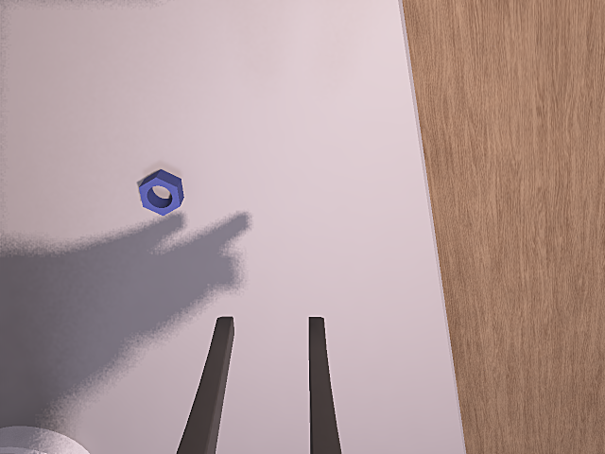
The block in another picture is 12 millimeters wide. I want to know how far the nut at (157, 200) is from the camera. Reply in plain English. It's about 247 millimeters away.
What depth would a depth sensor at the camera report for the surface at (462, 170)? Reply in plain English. I'd say 1232 millimeters.
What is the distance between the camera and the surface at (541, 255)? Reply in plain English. About 1376 millimeters from the camera.
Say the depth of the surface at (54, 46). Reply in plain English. 211 millimeters.
